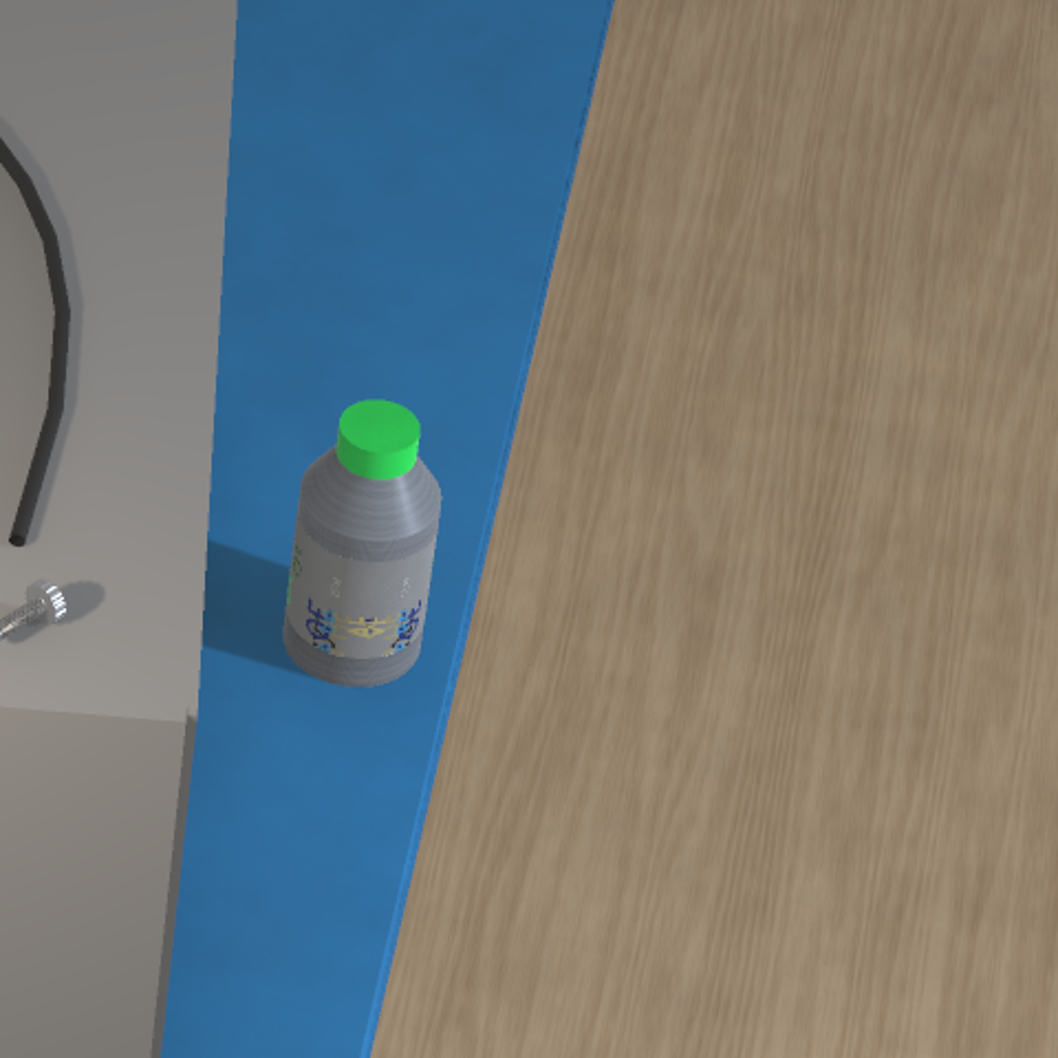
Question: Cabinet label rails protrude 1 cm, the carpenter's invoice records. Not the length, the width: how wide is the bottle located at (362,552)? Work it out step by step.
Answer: Depth ≈ 202.8 cm
Edge pixels: (296, 534), (432, 552)
Span in the image = √((432 − 296)² + (552 − 534)²) = 137 px
Focal length ≈ 5450 px
Actual span = depth × span in the image ÷ focal length = 202.8 × 137 ÷ 5450 = 5.1 cm
